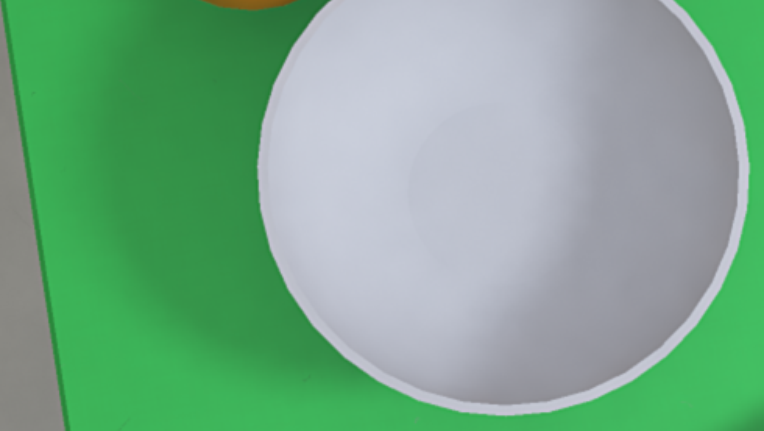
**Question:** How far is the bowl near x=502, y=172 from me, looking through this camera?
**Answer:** Roughly 77.7 centimetres.

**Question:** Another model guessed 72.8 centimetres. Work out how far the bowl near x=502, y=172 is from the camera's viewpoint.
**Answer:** Roughly 77.7 centimetres.

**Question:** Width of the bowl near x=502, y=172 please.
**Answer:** Roughly 14.8 centimetres.

